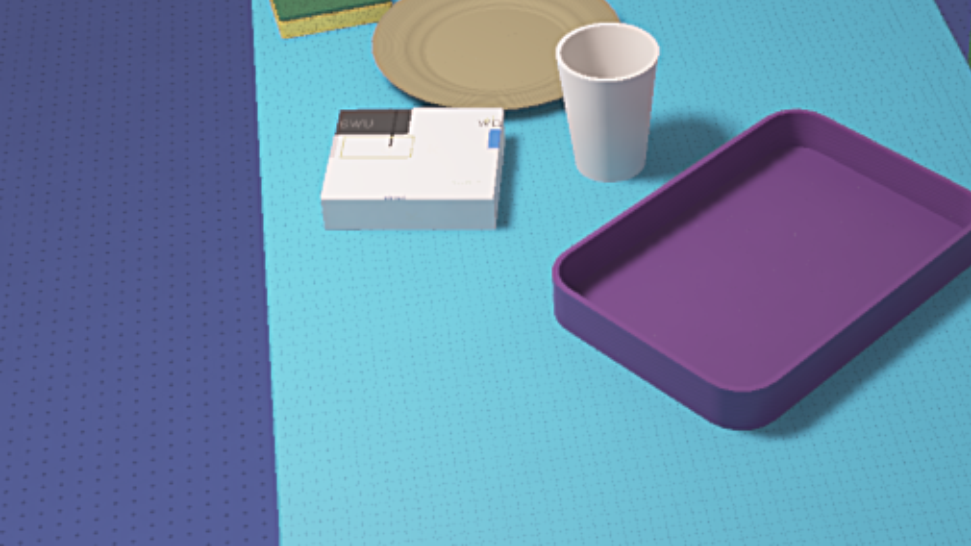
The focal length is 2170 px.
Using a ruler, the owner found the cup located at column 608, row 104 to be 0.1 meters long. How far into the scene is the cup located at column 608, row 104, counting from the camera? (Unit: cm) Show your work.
Physical span = 10.0 cm (as stated)
Endpoints: (607, 24), (607, 181)
Span in pixels = 181 - 24 = 157 px
Depth = focal length * physical span / span in pixels = 2170 * 10.0 / 157 = 138.2 cm
